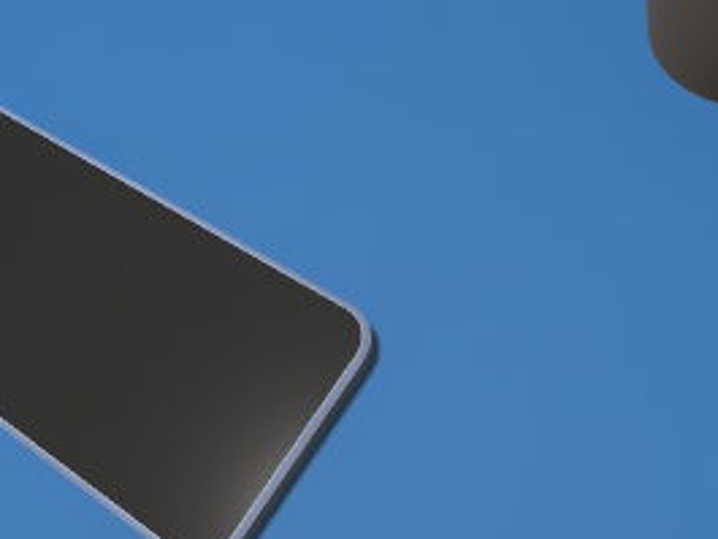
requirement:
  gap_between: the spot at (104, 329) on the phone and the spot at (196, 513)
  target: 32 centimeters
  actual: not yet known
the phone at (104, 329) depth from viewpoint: 26 centimeters
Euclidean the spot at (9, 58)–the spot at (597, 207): 18 centimeters
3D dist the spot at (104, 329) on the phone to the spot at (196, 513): 6 centimeters
